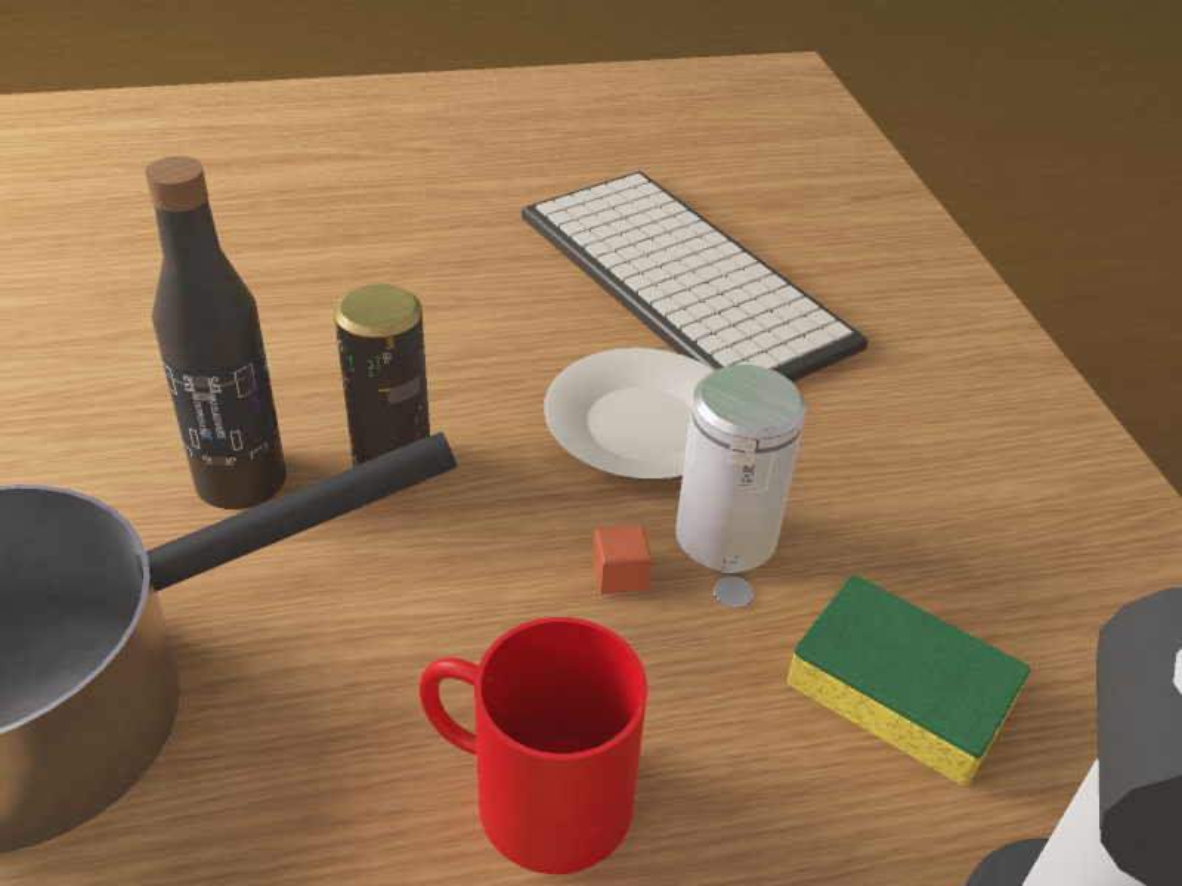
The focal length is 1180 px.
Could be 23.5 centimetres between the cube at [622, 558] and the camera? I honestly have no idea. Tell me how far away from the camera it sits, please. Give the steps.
True span ≈ 3.4 cm
Edge pixels: (594, 561), (650, 556)
Span in the image = √((650 - 594)² + (561 - 556)²) = 56 px
Distance from the camera = focal length × true span / span in the image = 1180 × 3.4 / 56 = 71.6 cm
